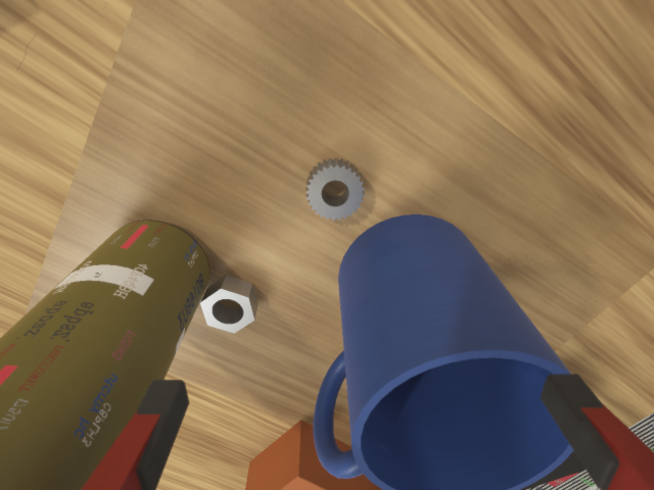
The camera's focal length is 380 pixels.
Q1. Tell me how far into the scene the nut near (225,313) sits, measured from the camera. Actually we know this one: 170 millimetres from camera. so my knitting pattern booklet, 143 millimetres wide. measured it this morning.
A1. 170 millimetres

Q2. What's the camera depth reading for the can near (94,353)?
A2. about 92 millimetres

